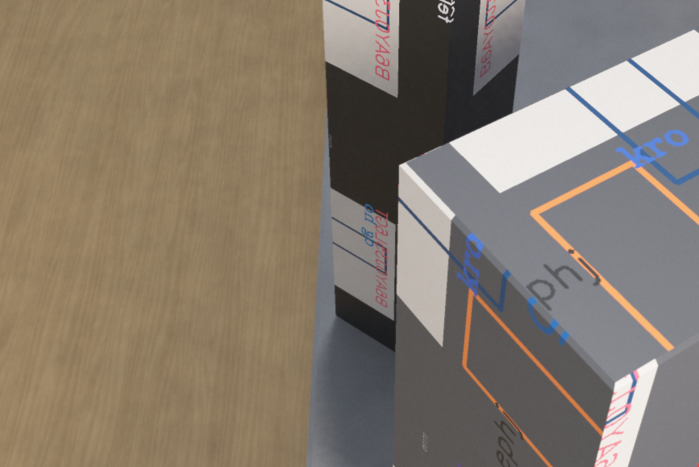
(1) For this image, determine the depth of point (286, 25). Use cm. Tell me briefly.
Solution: It's roughly 208.8 cm from the lens.
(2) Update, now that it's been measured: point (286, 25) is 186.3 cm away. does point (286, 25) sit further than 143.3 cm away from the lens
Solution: Yes
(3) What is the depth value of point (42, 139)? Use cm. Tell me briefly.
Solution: The depth is 169.4 cm.
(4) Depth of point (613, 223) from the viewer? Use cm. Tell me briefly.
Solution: It's 17.3 cm away.
